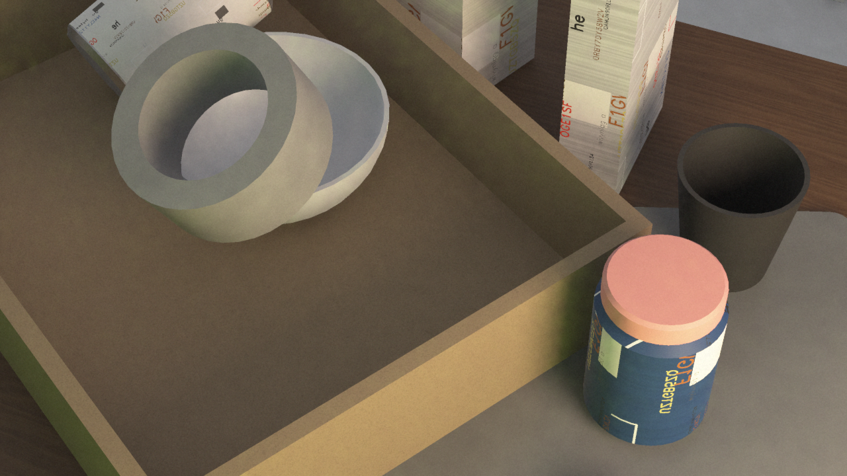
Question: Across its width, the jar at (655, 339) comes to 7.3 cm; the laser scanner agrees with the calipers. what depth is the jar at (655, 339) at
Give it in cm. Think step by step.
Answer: Physical size ≈ 7.3 cm (as stated)
Endpoints: (590, 327), (719, 352)
Size in the image = √((719 - 590)² + (352 - 327)²) = 131 px
Focal length ≈ 1490 px
Depth = focal length × physical size / size in the image = 1490 × 7.3 / 131 = 83.0 cm
